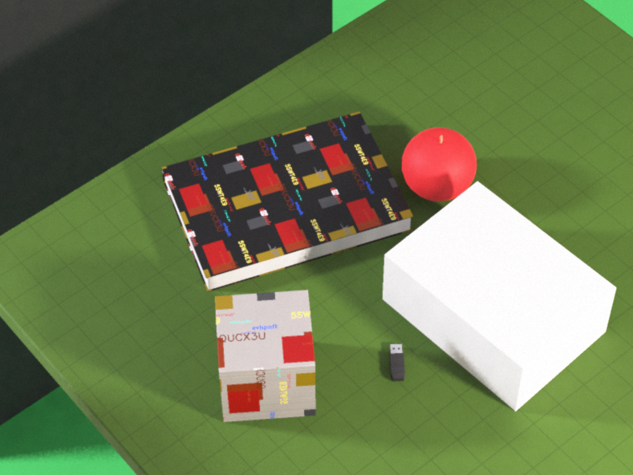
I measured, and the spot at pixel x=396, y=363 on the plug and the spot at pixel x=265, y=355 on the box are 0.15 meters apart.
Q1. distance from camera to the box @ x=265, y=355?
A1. 1.46 meters

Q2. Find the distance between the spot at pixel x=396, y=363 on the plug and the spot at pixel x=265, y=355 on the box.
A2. 0.15 meters

